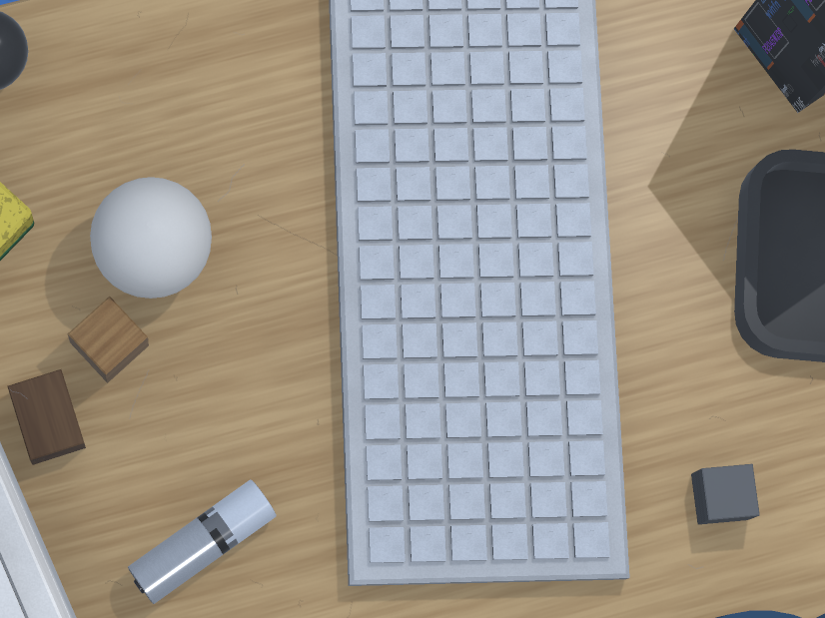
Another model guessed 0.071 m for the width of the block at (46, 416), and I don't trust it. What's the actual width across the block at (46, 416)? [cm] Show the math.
Depth: about 106.6 cm
Endpoints: (19, 425), (73, 408)
Size in the image = sqrt((73 - 19)^2 + (425 - 408)^2) = 57 px
Focal length: about 2300 px
Real size = depth * size in the image / focal length = 106.6 * 57 / 2300 = 2.6 cm
